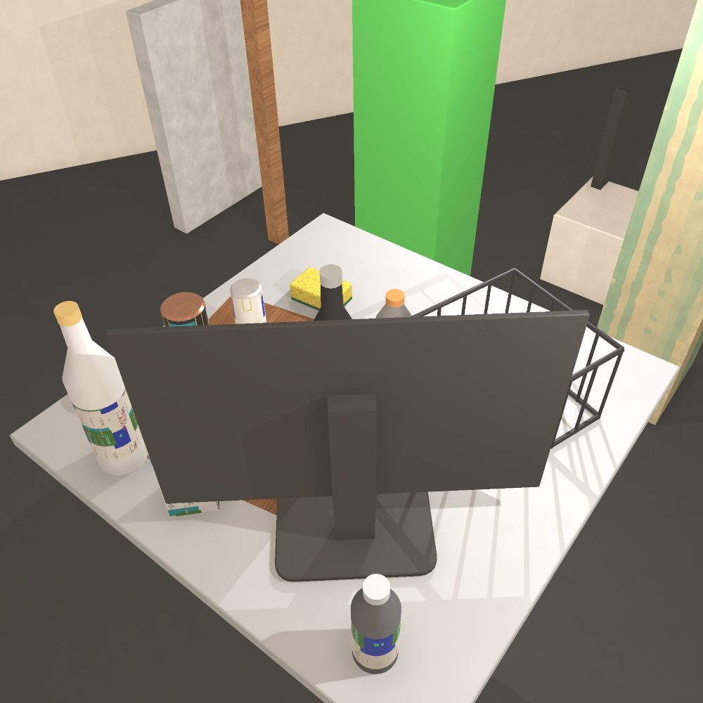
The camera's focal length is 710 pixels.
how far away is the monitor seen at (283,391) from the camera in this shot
80.1 centimeters
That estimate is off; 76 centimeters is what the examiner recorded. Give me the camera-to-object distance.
76 centimeters
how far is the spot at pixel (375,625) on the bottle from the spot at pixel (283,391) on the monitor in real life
26.1 centimeters
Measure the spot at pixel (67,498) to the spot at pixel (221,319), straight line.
92.4 centimeters
